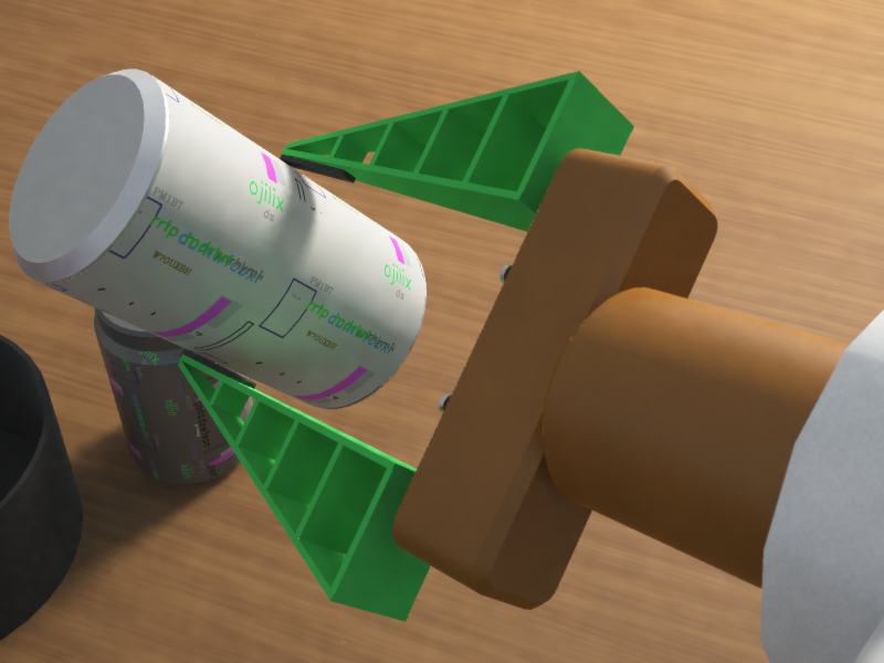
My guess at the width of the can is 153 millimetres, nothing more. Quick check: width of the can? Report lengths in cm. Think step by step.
Depth ≈ 34.5 cm
Endpoints: (162, 337), (279, 159)
Span in pixels = √((279 - 162)² + (337 - 159)²) = 213 px
Focal length ≈ 1160 px
Physical span = depth · span in pixels / focal length = 34.5 · 213 / 1160 = 6.3 cm
